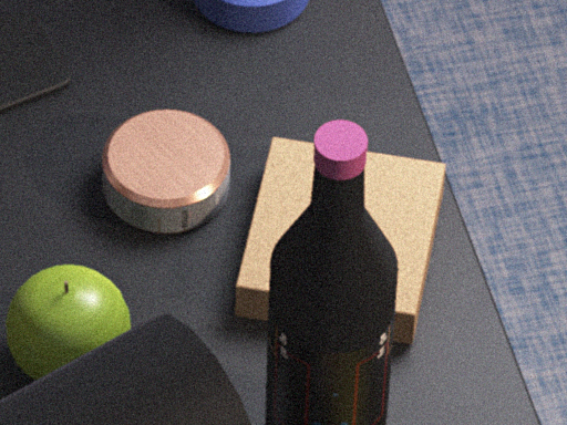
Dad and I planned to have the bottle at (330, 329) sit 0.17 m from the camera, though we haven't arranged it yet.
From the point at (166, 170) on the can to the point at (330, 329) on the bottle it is 0.29 m.
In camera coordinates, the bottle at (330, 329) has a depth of 1.99 m.
